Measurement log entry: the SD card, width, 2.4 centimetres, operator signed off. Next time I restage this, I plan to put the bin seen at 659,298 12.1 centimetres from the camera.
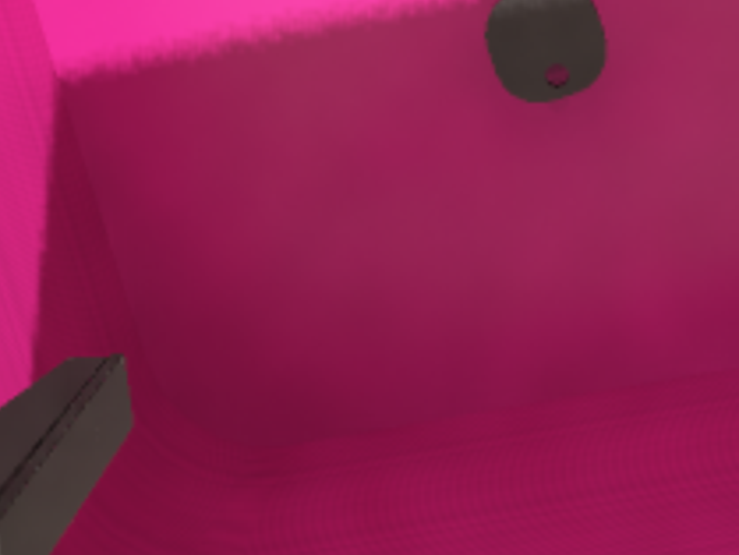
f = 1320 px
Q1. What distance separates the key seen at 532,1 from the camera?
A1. 21.5 centimetres

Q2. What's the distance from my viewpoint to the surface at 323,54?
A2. 22.7 centimetres

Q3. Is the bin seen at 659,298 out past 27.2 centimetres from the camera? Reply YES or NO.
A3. NO

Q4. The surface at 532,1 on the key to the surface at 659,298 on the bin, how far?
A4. 5.8 centimetres

